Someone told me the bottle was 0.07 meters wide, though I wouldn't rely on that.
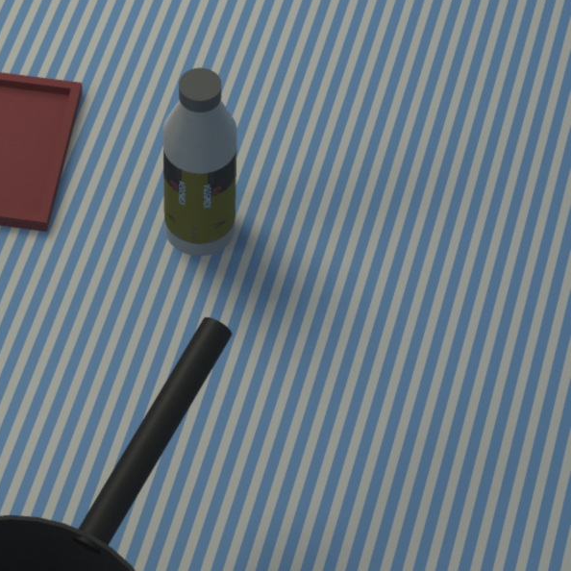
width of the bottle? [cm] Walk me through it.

Depth ≈ 176.2 cm
Edge pixels: (163, 161), (235, 161)
Span in the image = 235 − 163 = 72 px
Focal length ≈ 2470 px
Real span = depth × span in the image / focal length = 176.2 × 72 / 2470 = 5.1 cm
